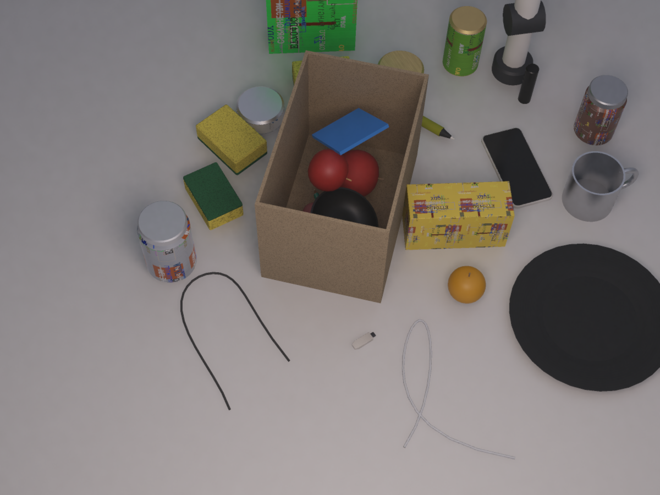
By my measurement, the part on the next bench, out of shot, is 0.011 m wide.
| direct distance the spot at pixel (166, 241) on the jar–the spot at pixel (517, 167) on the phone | 0.6 m |
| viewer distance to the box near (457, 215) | 1.7 m |
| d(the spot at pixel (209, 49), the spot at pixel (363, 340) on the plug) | 0.7 m |
